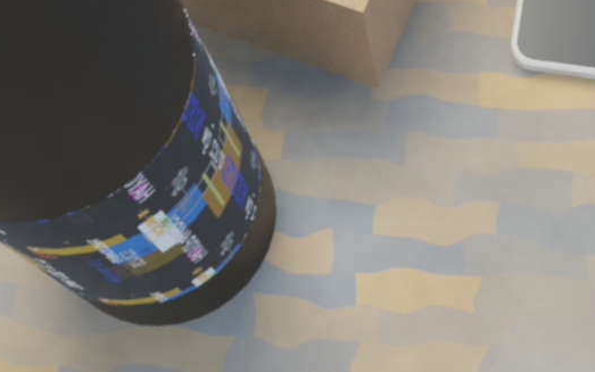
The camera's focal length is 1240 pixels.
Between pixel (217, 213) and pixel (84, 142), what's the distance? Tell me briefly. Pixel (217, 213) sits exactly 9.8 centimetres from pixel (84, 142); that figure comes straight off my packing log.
From what you told me, 9.8 centimetres.
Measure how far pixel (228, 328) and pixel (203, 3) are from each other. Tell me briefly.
I get 11.4 centimetres.
